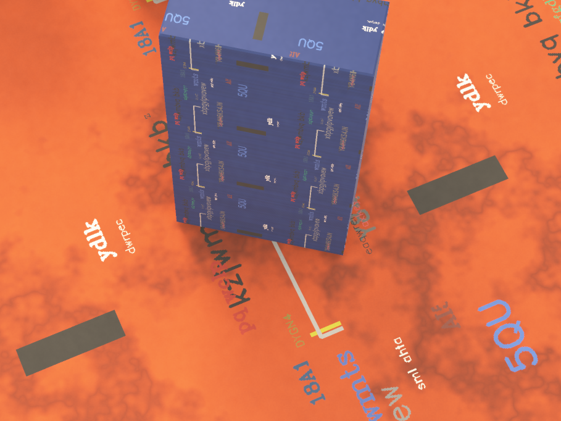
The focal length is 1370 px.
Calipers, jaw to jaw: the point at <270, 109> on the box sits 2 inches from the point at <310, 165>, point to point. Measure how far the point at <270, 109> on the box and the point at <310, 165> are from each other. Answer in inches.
2 inches
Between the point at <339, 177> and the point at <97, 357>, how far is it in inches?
6.5 inches
